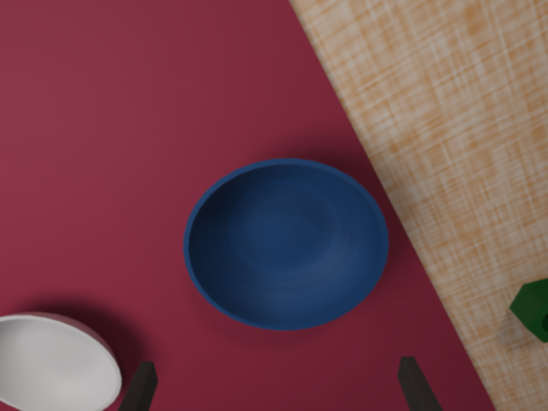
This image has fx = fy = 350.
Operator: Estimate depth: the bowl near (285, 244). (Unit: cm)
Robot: about 22.5 centimeters
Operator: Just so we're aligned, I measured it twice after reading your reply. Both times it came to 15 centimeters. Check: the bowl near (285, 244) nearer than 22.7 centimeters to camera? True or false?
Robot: true
